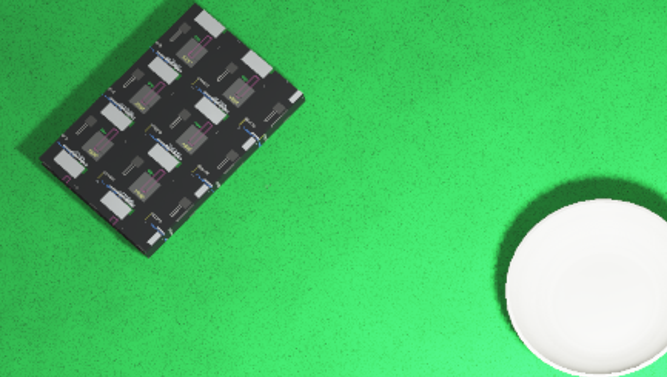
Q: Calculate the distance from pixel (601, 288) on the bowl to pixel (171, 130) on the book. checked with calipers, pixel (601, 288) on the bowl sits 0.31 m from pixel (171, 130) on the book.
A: 0.31 m
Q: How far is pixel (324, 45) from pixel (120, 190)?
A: 0.17 m
